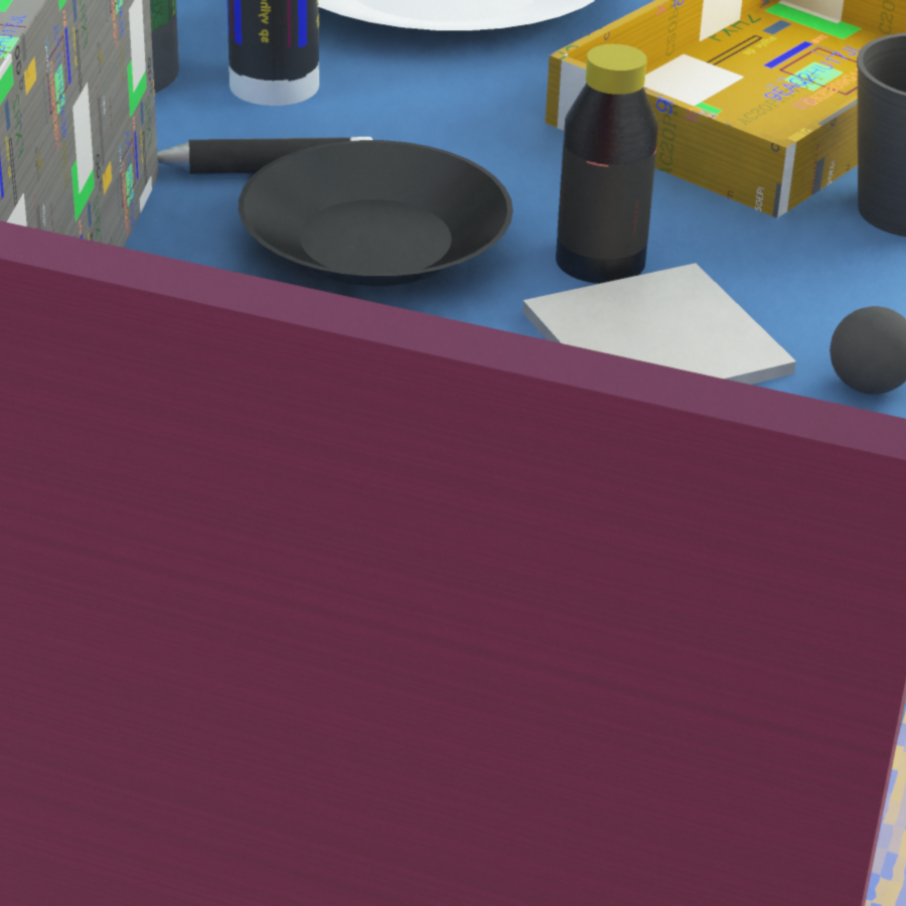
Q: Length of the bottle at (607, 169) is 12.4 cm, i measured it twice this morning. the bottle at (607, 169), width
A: roughly 4.8 cm
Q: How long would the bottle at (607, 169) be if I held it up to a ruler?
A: 12.4 cm
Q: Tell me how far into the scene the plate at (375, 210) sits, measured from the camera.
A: roughly 121.8 cm
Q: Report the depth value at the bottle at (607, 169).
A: roughly 113.5 cm
